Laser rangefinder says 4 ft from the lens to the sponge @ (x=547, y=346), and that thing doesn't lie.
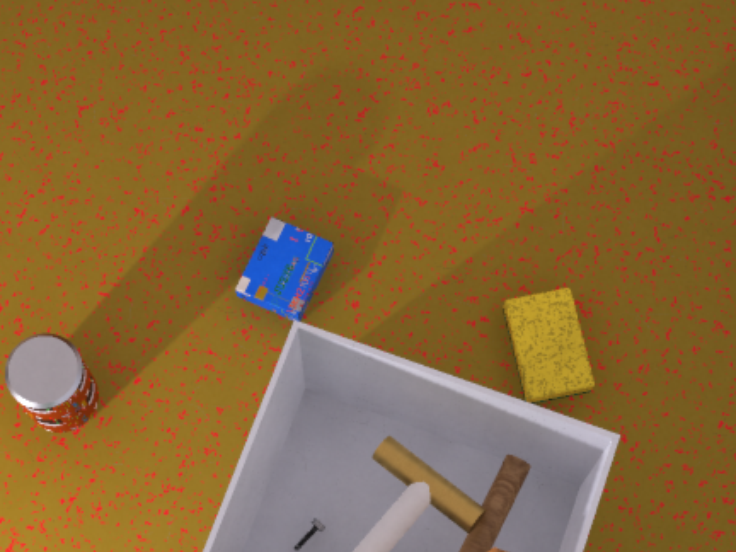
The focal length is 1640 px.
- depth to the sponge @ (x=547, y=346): 4 ft
